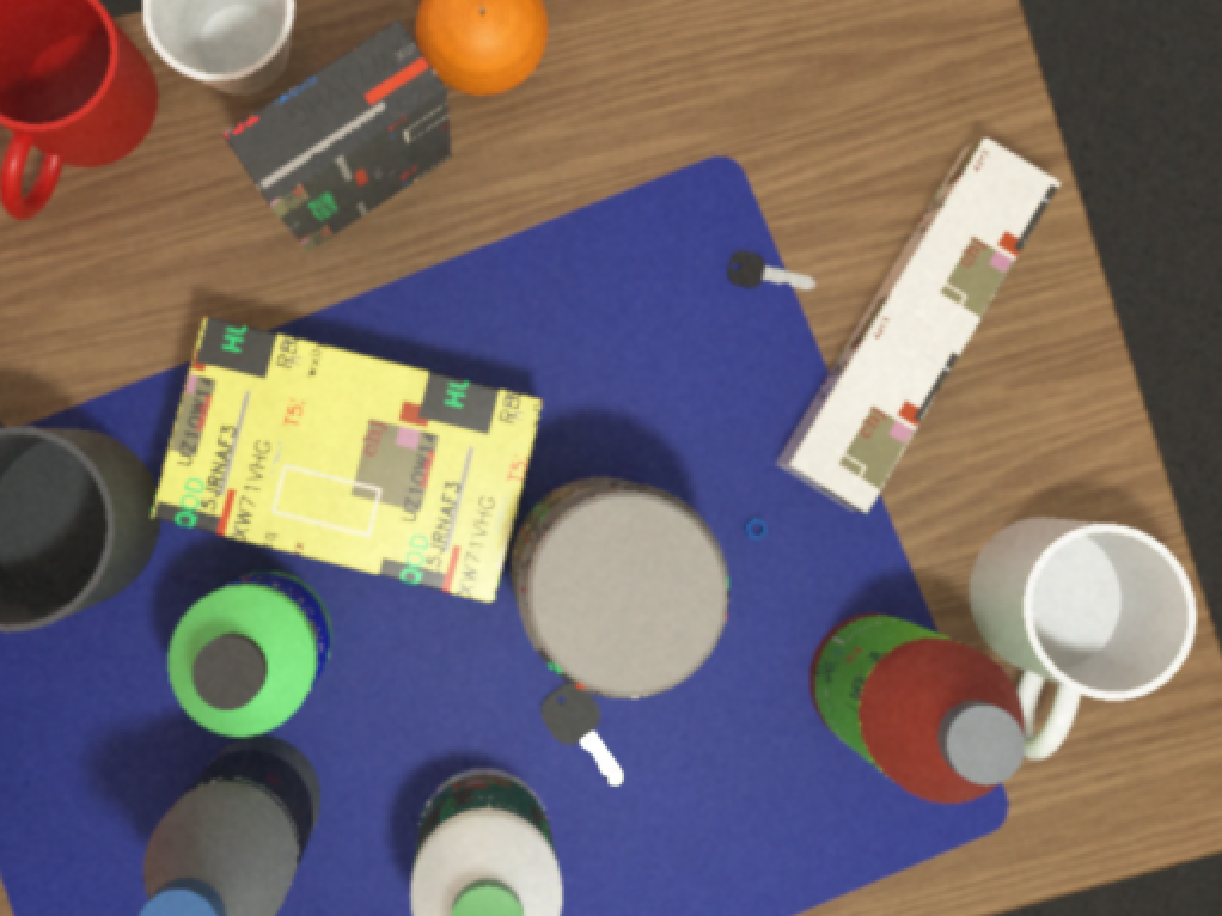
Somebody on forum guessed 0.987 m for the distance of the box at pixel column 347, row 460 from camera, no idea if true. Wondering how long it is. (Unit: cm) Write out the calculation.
Distance from the camera: about 78.4 cm
Edges: (178, 416), (517, 501)
Size in the image = sqrt((517 - 178)^2 + (501 - 416)^2) = 349 px
Focal length: about 1690 px
Actual size = distance from the camera * size in the image / focal length = 78.4 * 349 / 1690 = 16.2 cm
